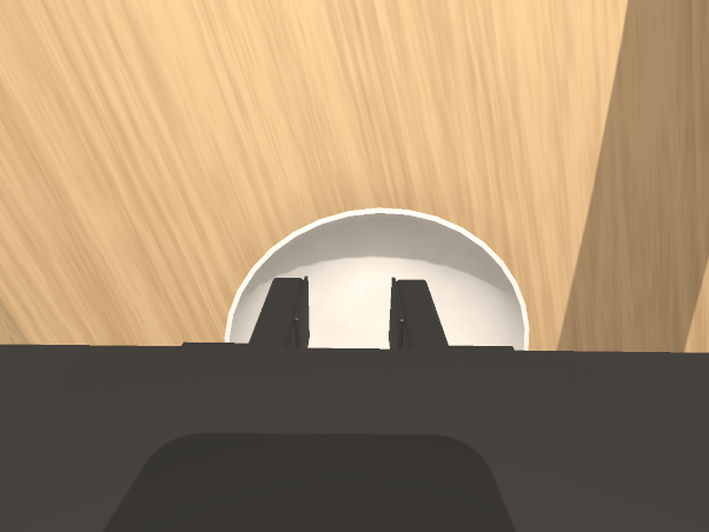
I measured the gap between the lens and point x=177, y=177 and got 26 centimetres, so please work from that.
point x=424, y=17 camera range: 23 centimetres
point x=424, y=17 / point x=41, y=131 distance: 22 centimetres
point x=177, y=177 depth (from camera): 26 centimetres
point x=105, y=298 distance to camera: 29 centimetres
